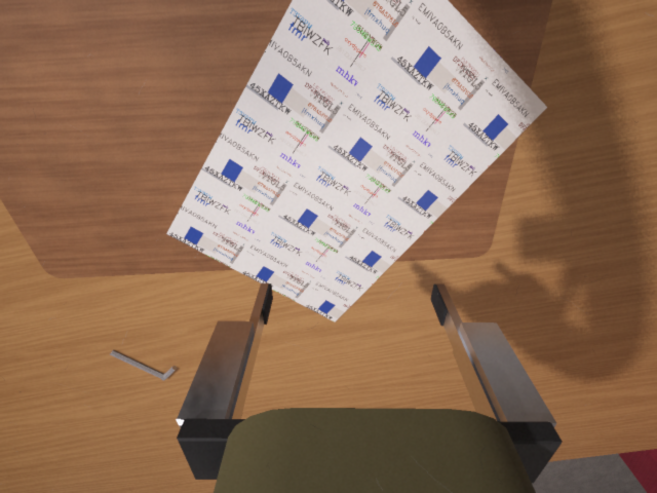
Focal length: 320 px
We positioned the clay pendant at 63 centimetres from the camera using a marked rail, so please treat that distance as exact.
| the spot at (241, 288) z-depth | 36 centimetres |
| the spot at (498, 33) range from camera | 24 centimetres |
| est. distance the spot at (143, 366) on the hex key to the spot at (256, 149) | 33 centimetres |
